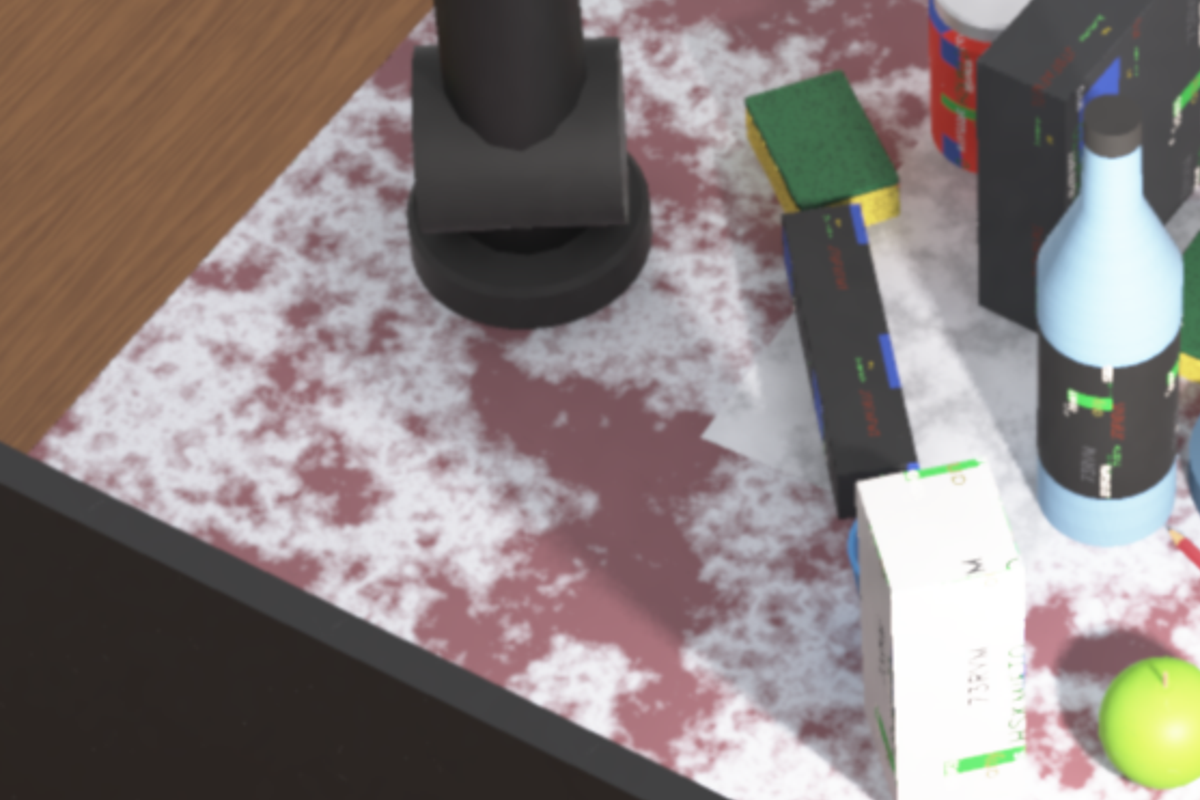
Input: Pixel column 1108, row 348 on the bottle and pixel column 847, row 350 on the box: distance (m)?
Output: About 0.22m, straight-line.
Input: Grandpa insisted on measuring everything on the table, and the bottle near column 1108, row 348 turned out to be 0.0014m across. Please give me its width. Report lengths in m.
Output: That 0.0014m doesn't fit this picture. I'd estimate 0.07m.
